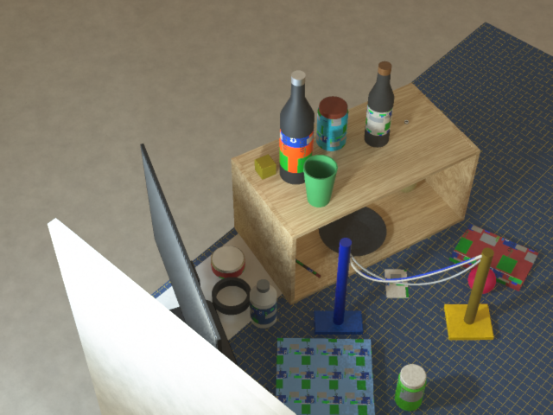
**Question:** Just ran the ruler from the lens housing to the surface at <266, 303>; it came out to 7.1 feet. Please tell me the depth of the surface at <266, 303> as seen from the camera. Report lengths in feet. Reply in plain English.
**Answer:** The camera is 7.1 feet from the surface at <266, 303>.

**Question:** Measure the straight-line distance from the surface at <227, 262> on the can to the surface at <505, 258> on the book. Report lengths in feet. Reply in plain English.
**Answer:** Straight line: 2.3 feet.

